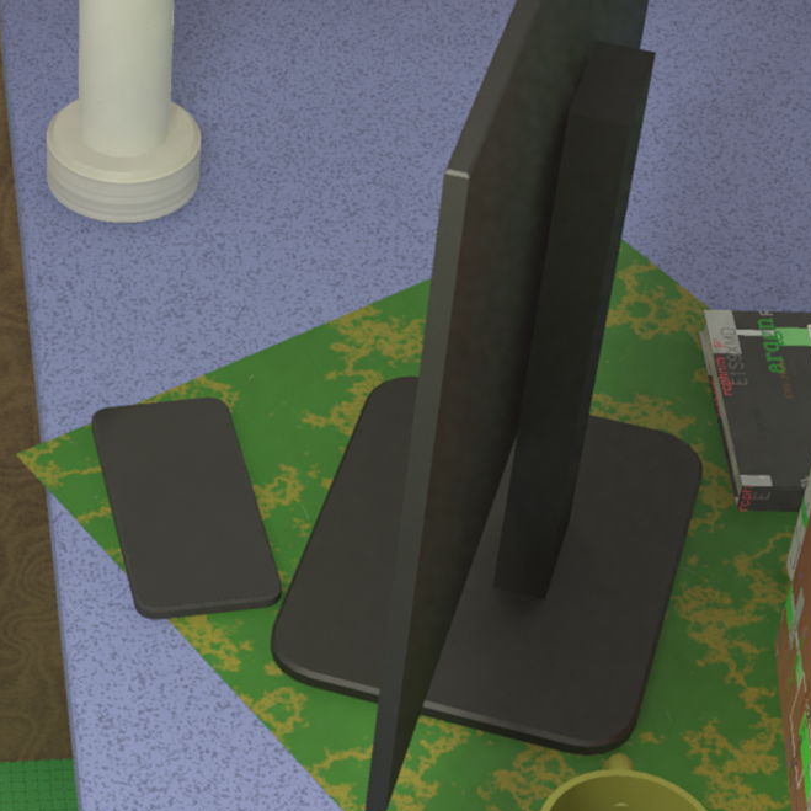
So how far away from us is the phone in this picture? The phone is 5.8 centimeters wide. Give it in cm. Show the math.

True size ≈ 5.8 cm (as stated)
Endpoints: (114, 524), (253, 491)
Size in pixels = sqrt((253 - 114)^2 + (524 - 491)^2) = 143 px
Focal length ≈ 2700 px
Depth = focal length * true size / size in pixels = 2700 * 5.8 / 143 = 109.5 cm
